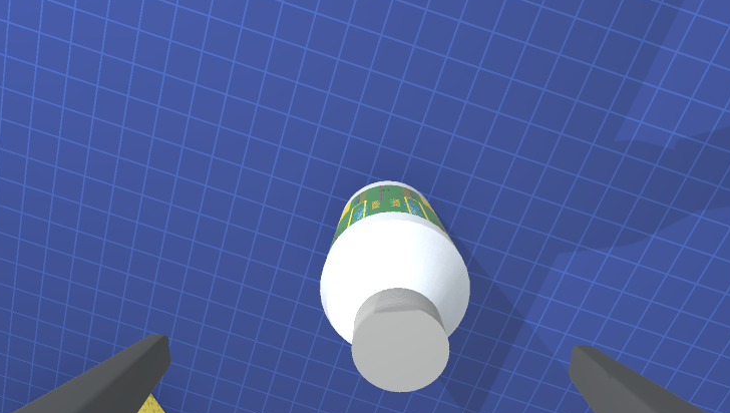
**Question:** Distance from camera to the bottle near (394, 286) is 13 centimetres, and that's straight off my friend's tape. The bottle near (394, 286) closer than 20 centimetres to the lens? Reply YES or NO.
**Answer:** YES

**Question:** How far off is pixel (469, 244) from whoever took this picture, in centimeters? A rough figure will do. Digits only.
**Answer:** 25

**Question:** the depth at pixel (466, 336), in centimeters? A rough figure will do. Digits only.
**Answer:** 26

